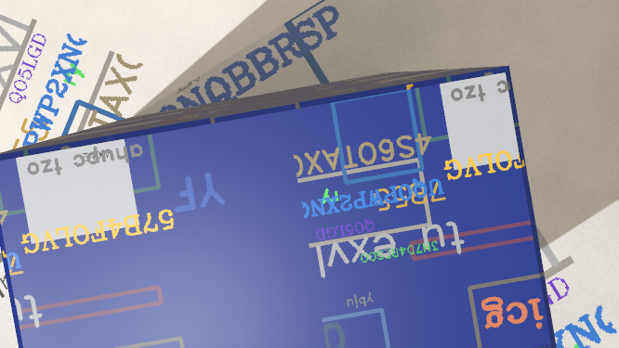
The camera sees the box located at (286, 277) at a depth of 175 mm.
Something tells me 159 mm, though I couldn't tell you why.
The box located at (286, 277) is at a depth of 175 mm.
